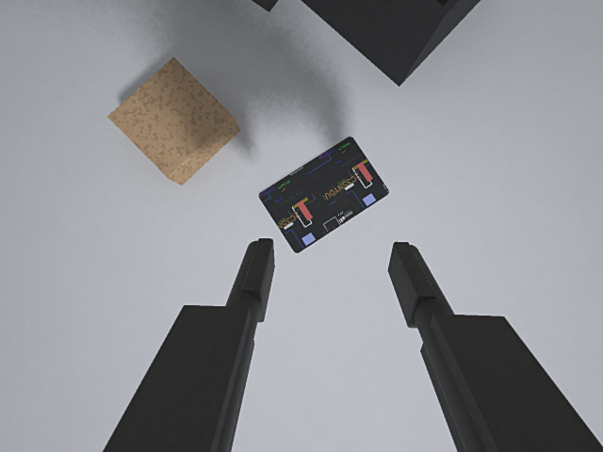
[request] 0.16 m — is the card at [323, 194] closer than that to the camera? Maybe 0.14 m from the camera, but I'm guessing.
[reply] no
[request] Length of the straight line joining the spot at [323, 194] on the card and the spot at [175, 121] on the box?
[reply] Looks like 0.11 m.
